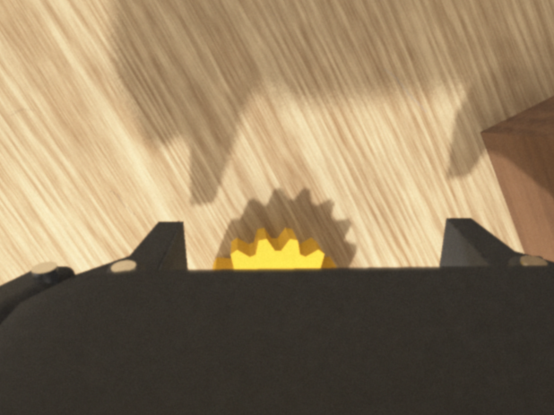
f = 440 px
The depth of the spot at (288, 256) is 124 mm.
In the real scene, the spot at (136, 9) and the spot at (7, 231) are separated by 73 mm, point to point.
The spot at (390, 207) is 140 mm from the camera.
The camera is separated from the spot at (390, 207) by 140 mm.
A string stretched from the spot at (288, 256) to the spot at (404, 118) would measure 55 mm.
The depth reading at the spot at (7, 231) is 131 mm.
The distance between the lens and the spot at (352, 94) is 132 mm.
